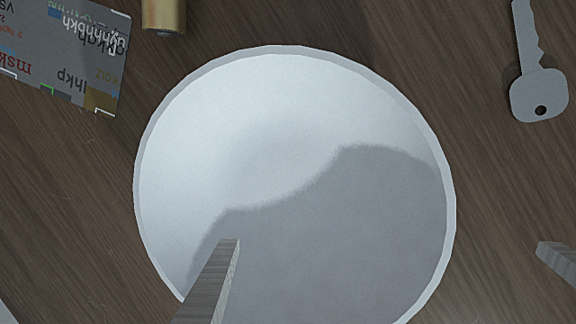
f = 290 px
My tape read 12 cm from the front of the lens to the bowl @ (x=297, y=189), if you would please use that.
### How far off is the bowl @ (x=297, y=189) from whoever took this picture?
12 cm

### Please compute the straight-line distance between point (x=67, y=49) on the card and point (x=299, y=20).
10.7 cm

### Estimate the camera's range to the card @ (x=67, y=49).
13.1 cm

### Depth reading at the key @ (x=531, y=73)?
9.5 cm

